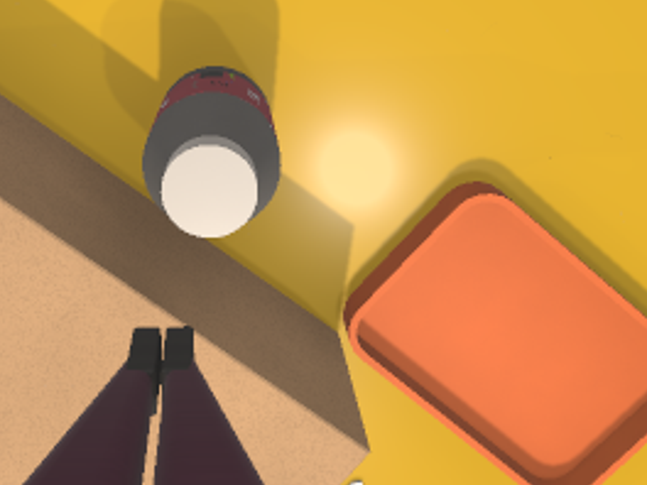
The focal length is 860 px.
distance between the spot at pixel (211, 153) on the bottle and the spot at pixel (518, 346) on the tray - 20.4 centimetres
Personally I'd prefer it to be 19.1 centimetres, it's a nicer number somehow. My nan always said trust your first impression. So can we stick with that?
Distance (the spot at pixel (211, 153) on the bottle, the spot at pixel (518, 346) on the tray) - 20.4 centimetres
